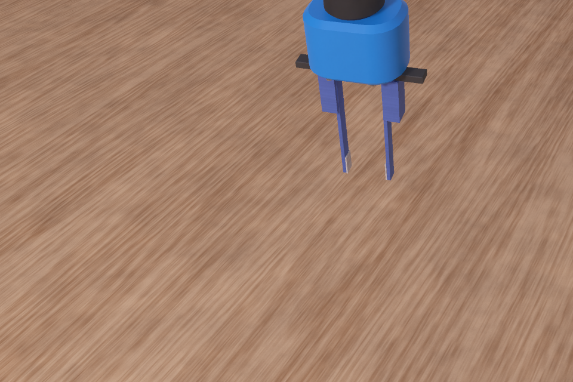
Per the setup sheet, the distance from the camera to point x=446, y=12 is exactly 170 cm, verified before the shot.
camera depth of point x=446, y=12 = 170 cm
